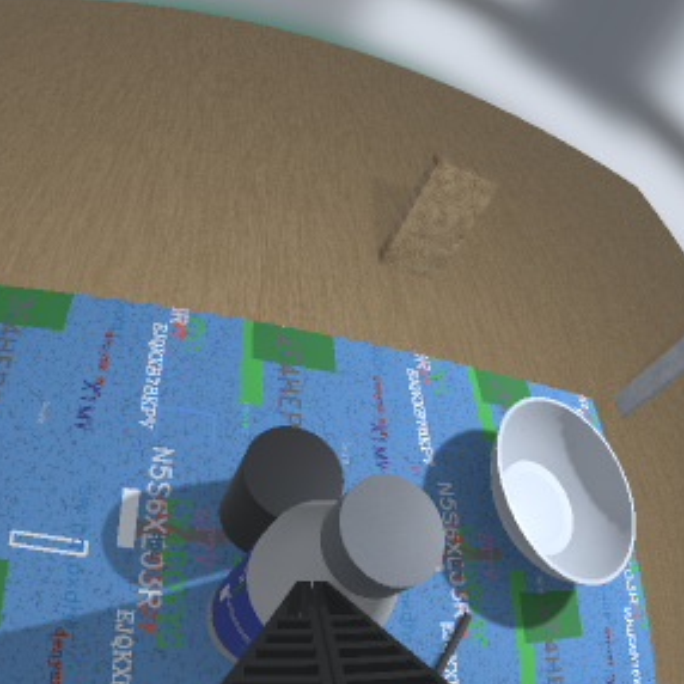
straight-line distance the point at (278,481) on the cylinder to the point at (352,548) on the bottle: 10 cm
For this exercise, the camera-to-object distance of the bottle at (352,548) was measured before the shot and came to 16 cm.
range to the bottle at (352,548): 16 cm
